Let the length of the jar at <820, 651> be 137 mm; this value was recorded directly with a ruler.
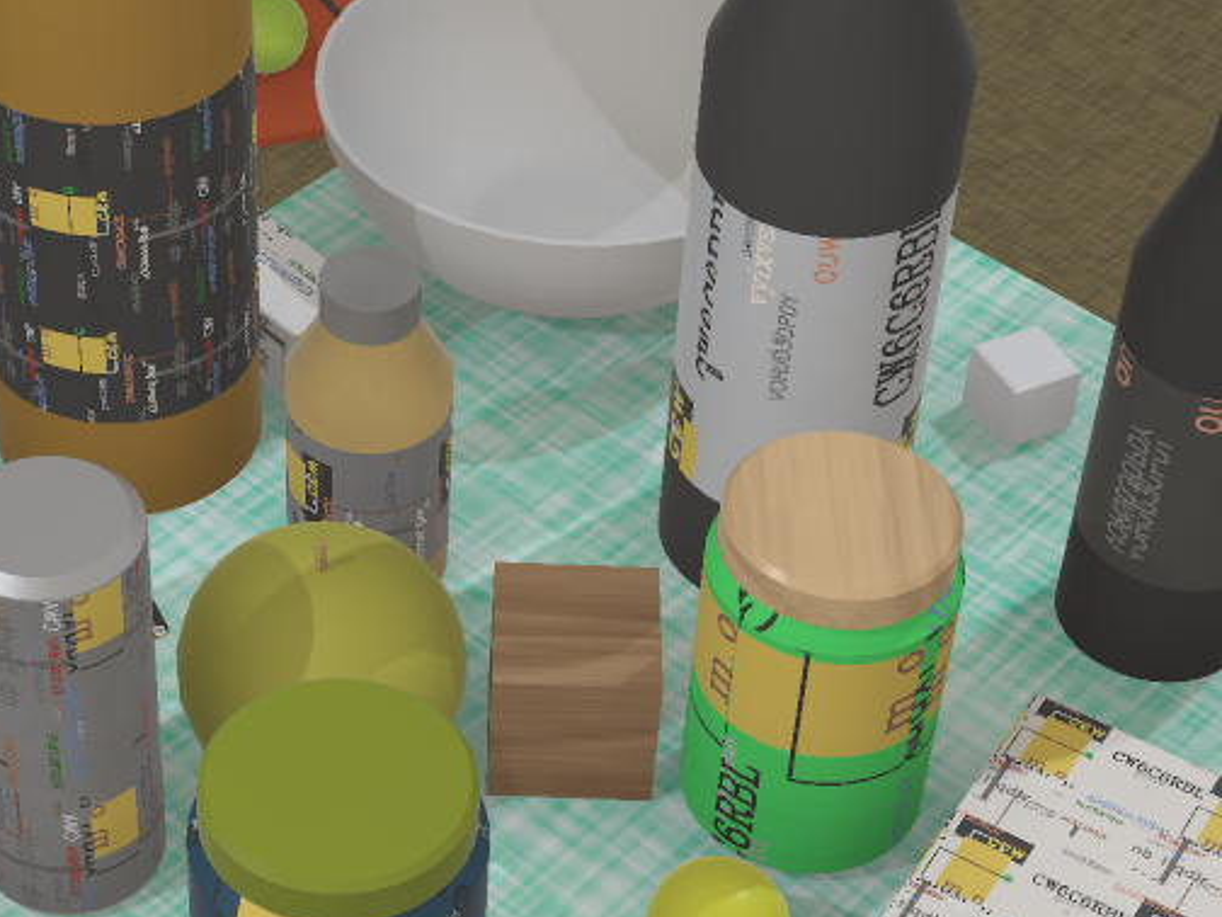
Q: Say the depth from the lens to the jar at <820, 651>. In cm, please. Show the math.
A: Real span = 13.7 cm, as given
Opposite edges: (774, 866), (860, 435)
Span in pixels = √((860 - 774)² + (866 - 435)²) = 439 px
Focal length ≈ 3100 px
Distance = focal length × real span / span in pixels = 3100 × 13.7 / 439 = 96.7 cm
